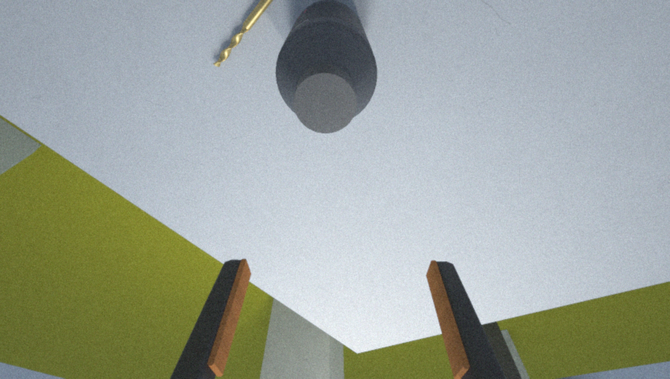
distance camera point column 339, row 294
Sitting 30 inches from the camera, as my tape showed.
Using the given value, 30 inches.
